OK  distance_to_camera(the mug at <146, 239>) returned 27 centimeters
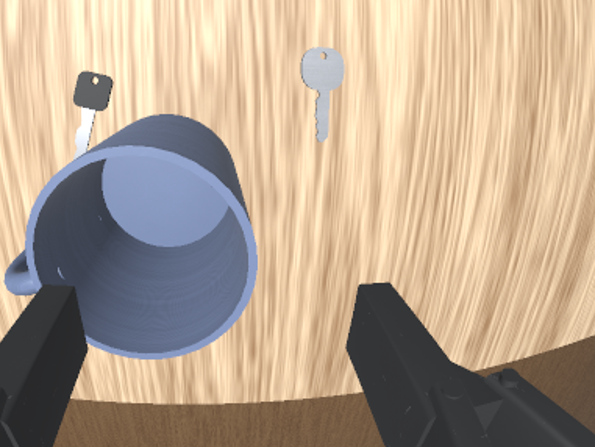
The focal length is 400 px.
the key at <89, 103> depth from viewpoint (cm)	23
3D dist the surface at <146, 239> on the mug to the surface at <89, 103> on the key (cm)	10
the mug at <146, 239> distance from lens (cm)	27
